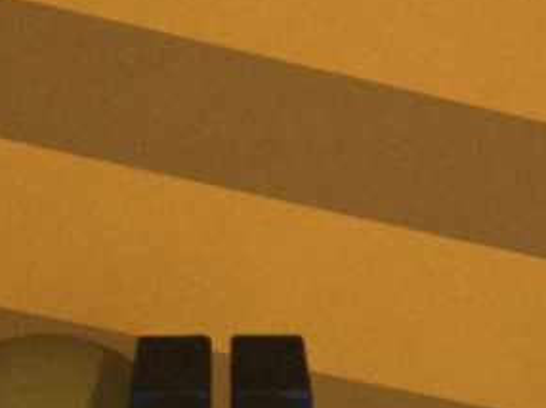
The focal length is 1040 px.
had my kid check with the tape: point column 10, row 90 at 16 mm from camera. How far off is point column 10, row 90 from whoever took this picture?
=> That 16 mm doesn't fit this picture. I'd estimate 15.8 cm.
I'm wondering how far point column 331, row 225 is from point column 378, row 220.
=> 0.8 cm.
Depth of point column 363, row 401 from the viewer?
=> 18 cm.
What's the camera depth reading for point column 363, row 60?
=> 15.9 cm.
